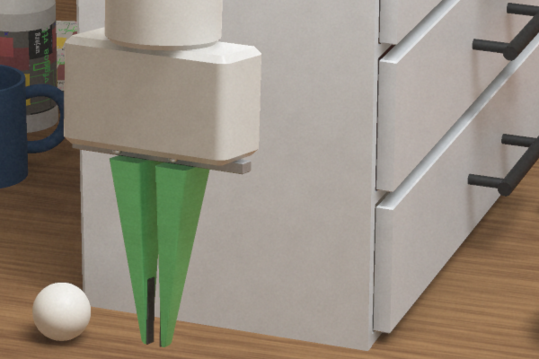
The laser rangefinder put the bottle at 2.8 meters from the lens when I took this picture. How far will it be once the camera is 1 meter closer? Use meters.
1.8 meters
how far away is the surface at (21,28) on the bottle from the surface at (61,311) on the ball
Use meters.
~0.51 meters
